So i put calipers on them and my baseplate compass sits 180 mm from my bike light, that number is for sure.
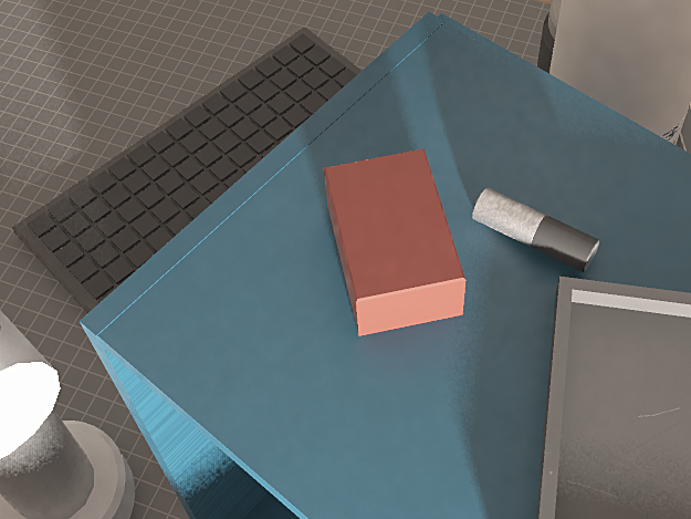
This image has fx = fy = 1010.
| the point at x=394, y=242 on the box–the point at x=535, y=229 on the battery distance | 59 mm. |
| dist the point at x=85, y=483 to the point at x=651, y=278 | 383 mm. |
